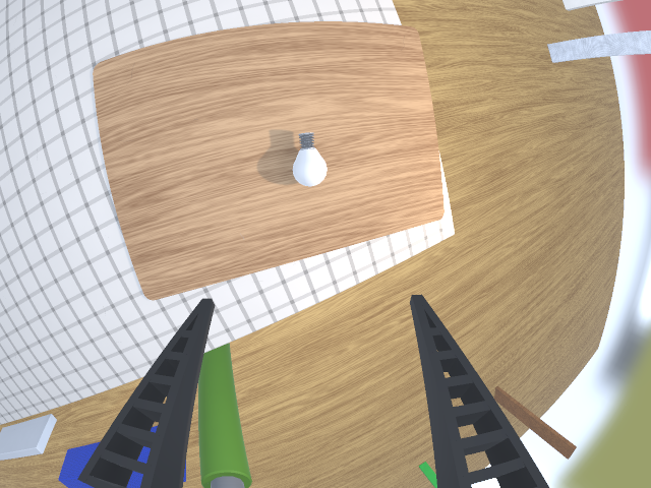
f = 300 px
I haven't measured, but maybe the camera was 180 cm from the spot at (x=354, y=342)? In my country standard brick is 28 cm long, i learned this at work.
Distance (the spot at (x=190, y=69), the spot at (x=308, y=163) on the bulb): 16.3 cm
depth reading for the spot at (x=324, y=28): 28.4 cm
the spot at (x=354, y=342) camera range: 148.6 cm
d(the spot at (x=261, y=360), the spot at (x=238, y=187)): 121.9 cm
